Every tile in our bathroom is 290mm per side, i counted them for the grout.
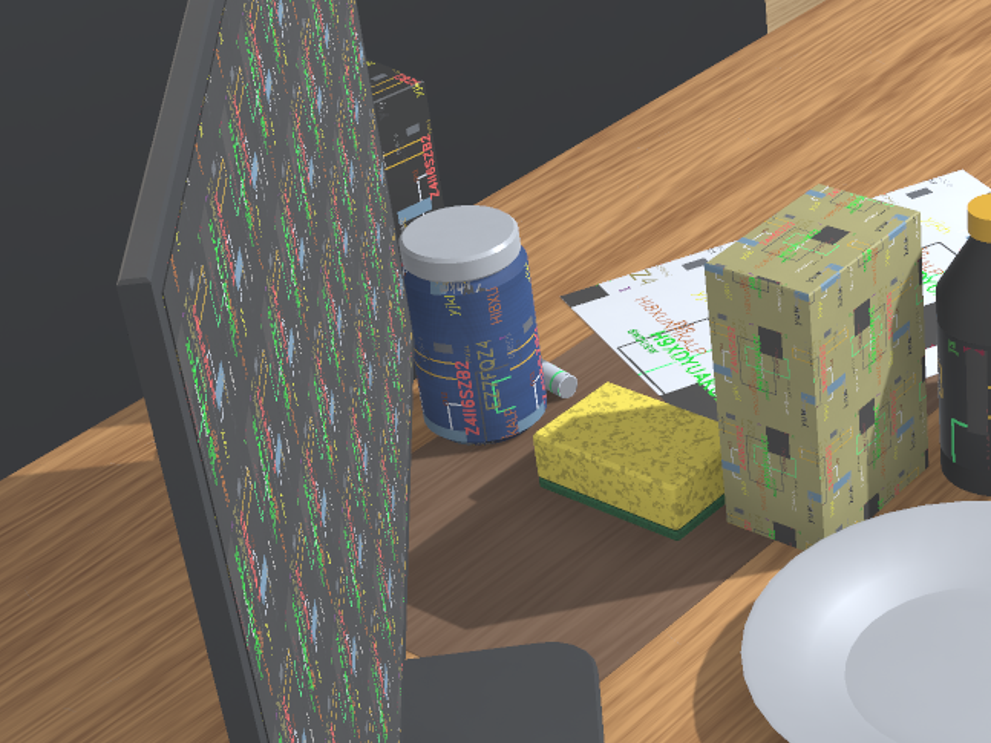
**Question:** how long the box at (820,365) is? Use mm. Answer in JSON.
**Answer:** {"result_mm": 179}

